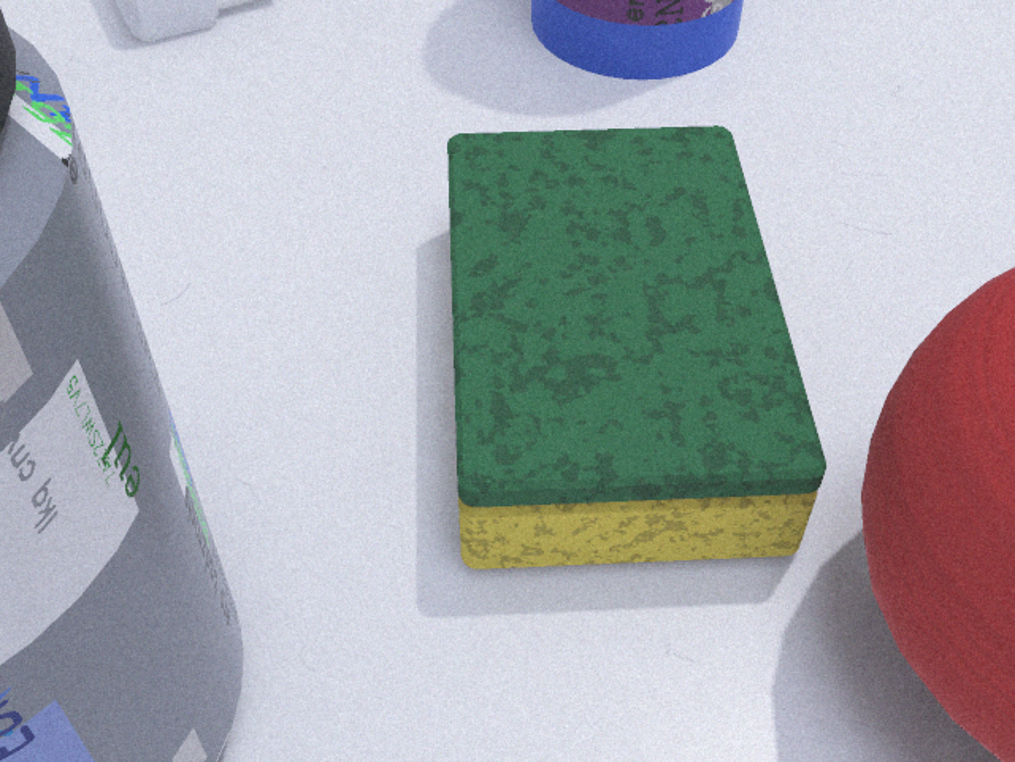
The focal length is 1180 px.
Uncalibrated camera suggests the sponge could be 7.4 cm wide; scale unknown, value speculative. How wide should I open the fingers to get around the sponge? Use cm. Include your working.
Distance ≈ 19.5 cm
Edges: (453, 352), (789, 338)
Size in the image = √((789 − 453)² + (352 − 338)²) = 336 px
Actual size = distance × size in the image ÷ focal length = 19.5 × 336 ÷ 1180 = 5.6 cm
